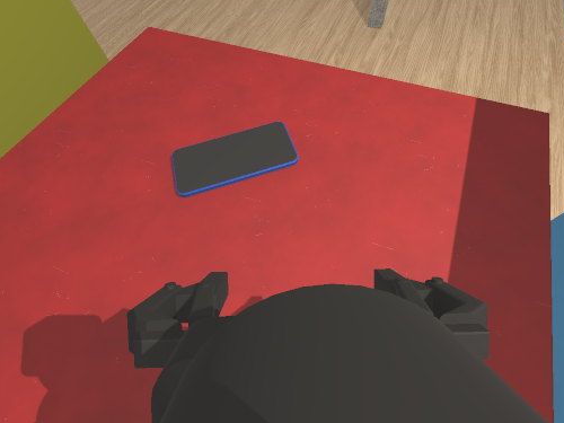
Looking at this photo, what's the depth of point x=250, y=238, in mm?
329 millimeters
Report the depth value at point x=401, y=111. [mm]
398 millimeters
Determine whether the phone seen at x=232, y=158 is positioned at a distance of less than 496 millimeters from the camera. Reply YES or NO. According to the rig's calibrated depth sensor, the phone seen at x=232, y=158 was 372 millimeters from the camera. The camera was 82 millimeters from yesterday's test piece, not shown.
YES
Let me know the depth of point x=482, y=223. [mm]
317 millimeters
